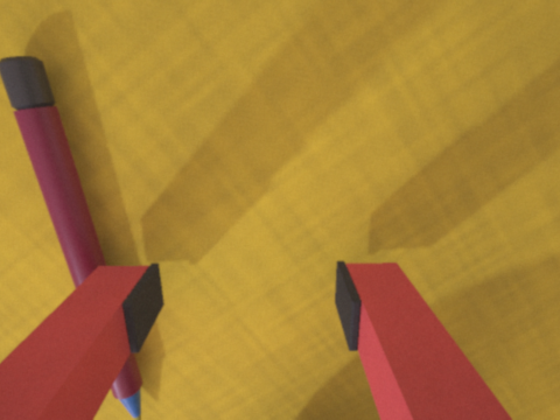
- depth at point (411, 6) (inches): 3
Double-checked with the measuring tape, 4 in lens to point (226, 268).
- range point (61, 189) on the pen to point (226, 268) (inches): 2
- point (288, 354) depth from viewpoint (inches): 4
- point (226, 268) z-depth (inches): 4
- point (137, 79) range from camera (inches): 3
